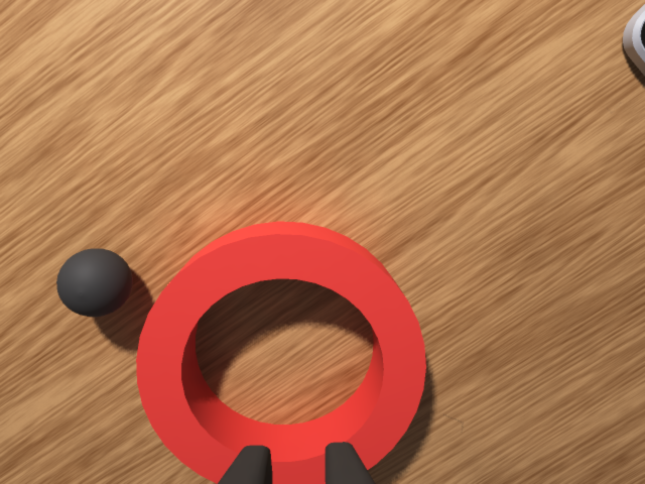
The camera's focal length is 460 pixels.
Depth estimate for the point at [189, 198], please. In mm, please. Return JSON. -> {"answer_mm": 179}
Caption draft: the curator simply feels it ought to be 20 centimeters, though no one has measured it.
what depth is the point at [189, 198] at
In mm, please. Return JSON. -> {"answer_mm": 179}
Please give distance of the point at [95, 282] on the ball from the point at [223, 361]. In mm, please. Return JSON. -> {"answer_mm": 63}
